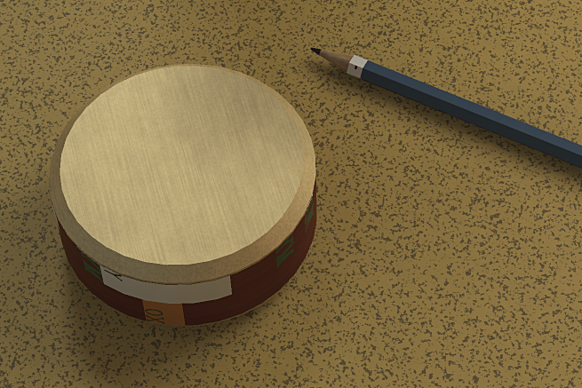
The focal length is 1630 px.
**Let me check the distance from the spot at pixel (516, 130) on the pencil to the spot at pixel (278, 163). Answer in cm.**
Approximately 9.1cm.

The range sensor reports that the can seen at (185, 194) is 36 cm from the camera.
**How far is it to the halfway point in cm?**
That would be 18cm.

